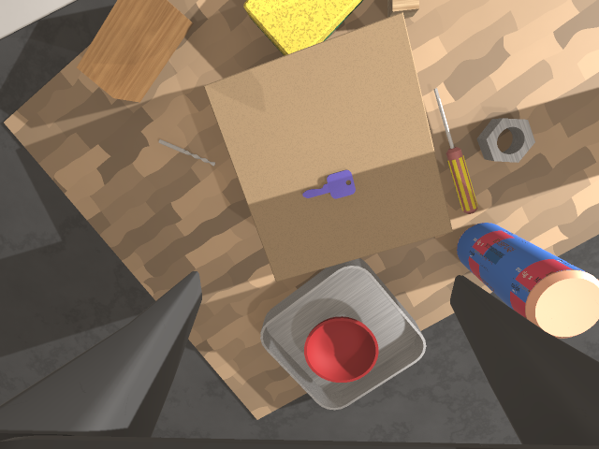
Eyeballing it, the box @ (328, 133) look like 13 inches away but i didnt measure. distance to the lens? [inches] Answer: 10.2 inches
